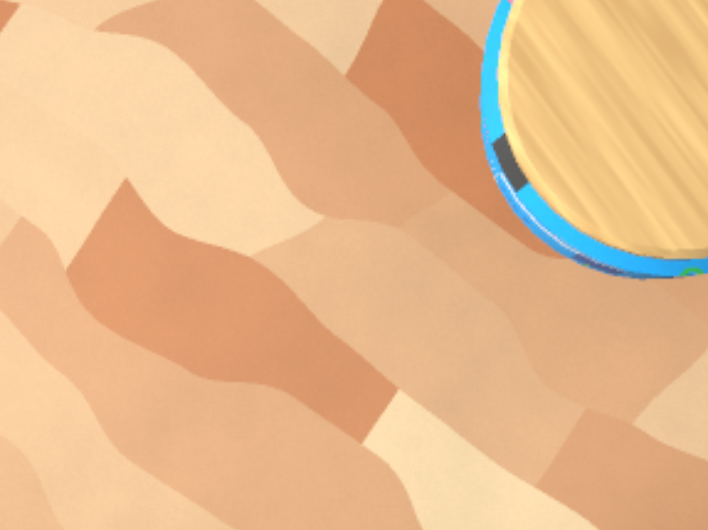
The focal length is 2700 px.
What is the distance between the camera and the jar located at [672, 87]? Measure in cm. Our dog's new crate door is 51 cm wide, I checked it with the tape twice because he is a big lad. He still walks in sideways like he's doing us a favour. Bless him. 56.9 cm
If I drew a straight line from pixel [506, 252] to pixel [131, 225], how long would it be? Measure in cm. 9.5 cm
